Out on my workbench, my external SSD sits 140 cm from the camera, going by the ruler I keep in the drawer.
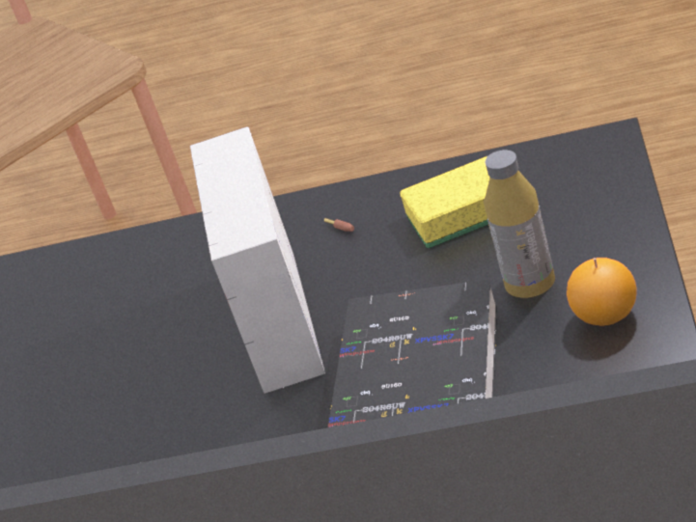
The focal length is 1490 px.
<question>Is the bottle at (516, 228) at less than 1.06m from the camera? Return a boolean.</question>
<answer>false</answer>
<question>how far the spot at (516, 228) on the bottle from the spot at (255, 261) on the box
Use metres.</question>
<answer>0.26m</answer>
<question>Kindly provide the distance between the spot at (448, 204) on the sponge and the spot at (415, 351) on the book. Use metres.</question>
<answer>0.23m</answer>
